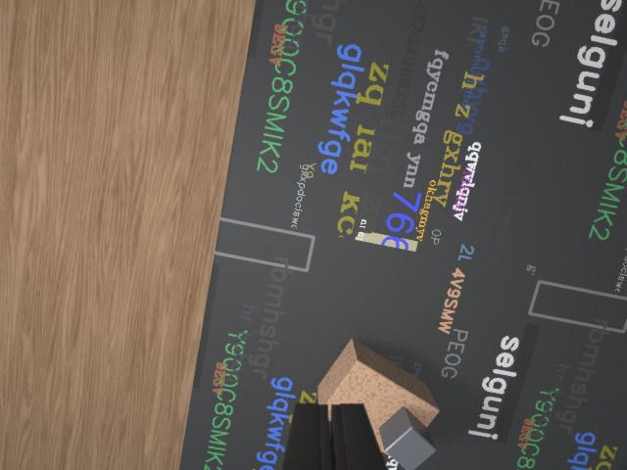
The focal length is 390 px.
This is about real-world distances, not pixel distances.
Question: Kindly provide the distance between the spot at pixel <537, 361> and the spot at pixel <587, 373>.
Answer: 0.048 meters

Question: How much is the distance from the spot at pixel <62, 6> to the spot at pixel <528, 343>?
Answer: 1.082 meters

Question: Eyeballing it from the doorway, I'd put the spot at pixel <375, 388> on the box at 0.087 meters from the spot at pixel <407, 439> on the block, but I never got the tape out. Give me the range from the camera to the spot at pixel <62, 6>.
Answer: 0.862 meters

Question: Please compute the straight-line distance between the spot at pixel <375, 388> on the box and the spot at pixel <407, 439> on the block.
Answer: 0.042 meters

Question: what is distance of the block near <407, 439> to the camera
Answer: 0.29 meters

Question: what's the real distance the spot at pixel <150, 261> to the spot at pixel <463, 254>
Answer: 0.811 meters

